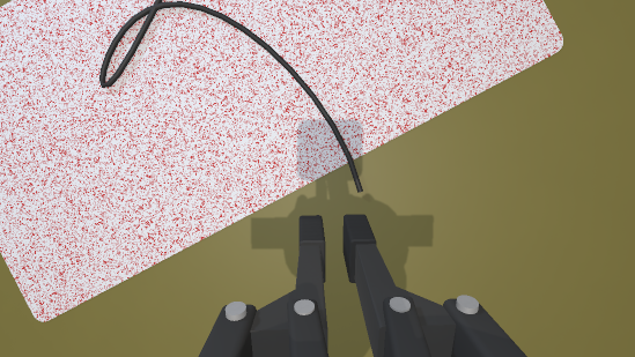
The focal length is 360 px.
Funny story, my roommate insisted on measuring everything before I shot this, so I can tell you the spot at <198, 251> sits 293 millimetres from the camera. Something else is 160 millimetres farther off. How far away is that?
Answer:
453 millimetres
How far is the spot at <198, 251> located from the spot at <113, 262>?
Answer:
72 millimetres
